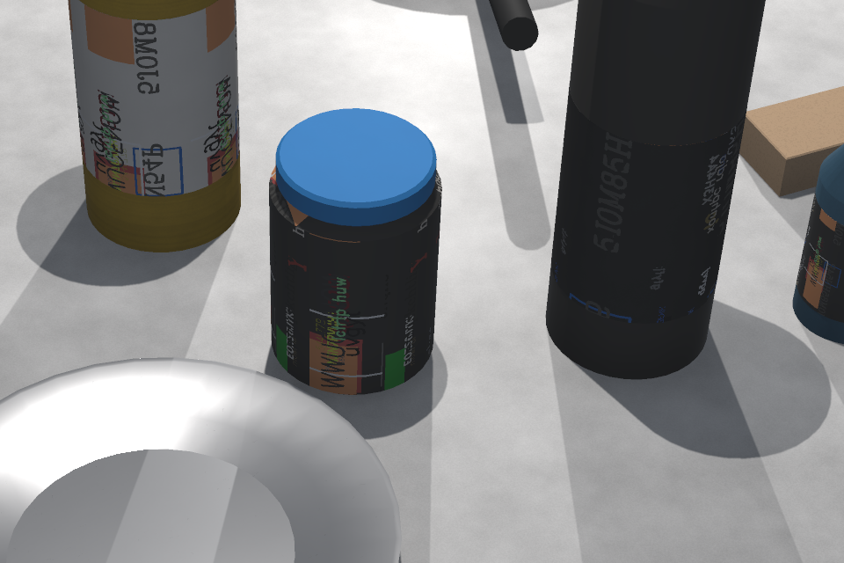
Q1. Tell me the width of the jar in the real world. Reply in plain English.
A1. I'd put it at 84 millimeters.

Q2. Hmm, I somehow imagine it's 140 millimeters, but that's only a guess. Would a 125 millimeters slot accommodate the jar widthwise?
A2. Yes

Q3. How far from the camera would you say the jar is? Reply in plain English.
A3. About 1001 millimeters from the camera.

